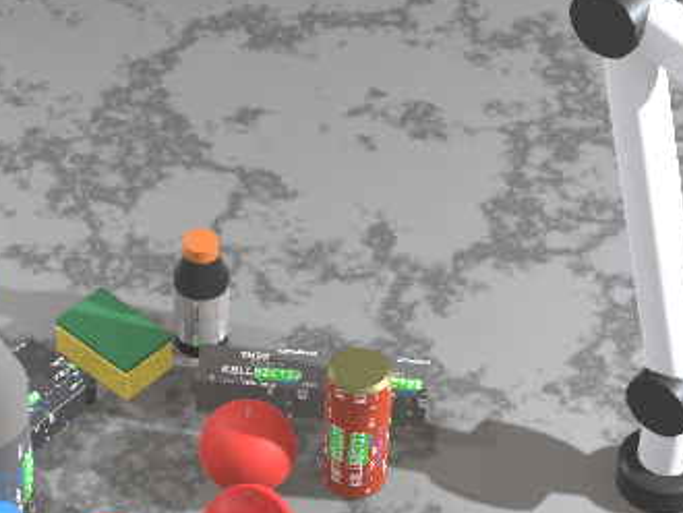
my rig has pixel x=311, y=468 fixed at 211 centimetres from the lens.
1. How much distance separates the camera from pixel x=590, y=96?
The camera is 244 centimetres from pixel x=590, y=96.
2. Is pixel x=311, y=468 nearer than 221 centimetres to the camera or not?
Yes.
